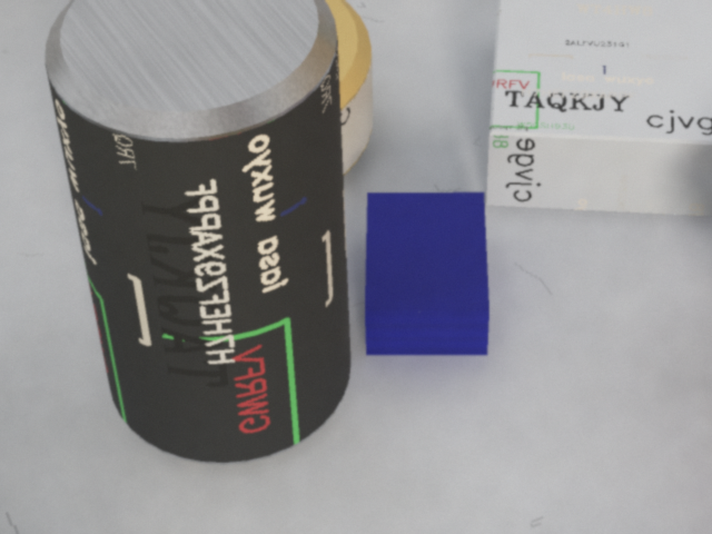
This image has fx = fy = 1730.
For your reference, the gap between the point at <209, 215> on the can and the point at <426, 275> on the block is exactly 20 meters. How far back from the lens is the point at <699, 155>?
~0.496 meters
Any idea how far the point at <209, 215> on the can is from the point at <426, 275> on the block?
Roughly 0.105 meters. The 20 meters figure must have the wrong number or unit.
